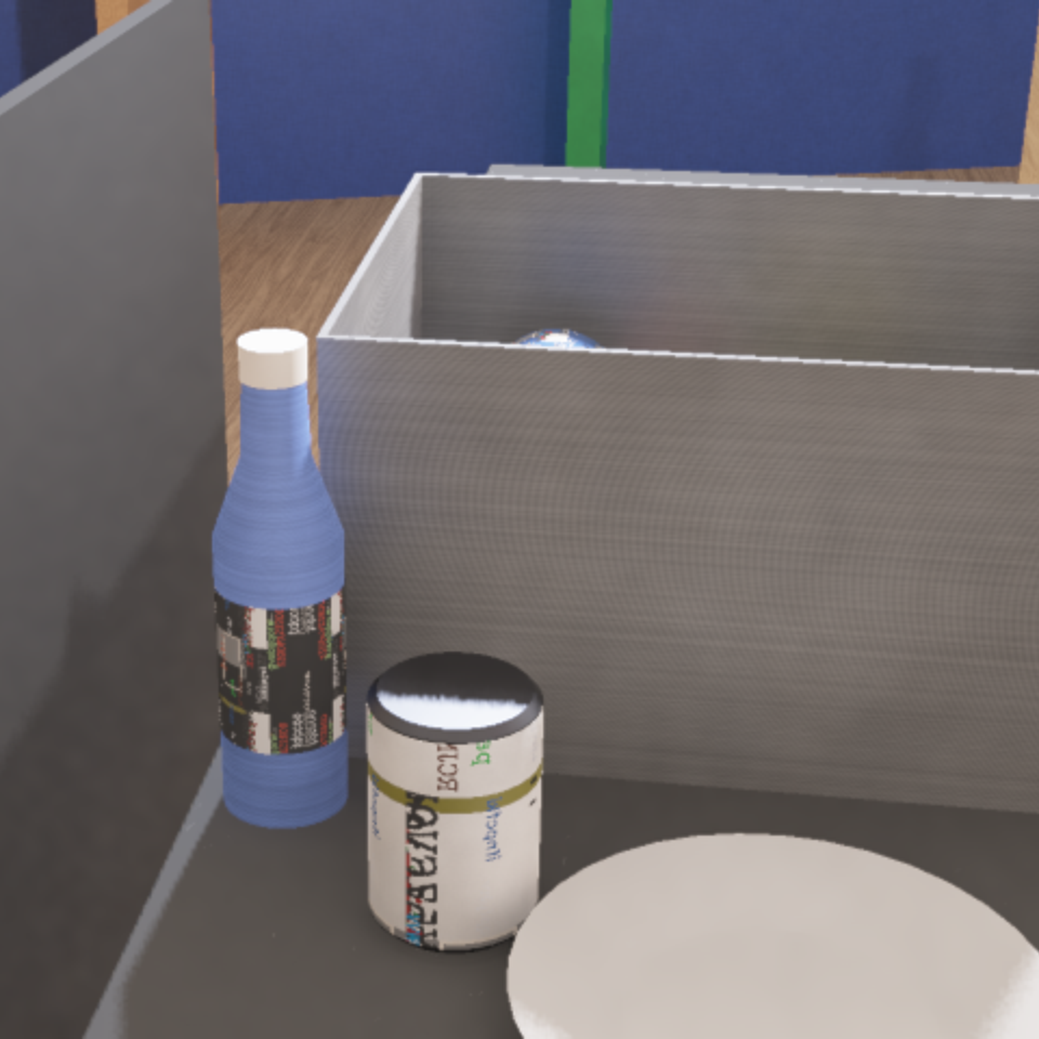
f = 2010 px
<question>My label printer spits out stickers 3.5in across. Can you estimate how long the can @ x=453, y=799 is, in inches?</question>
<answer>5in</answer>
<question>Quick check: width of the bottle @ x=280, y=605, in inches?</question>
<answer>2.3in</answer>
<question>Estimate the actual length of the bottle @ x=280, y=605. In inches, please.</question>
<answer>9.3in</answer>
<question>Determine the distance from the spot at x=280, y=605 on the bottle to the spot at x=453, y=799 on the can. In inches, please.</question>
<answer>5.2in</answer>
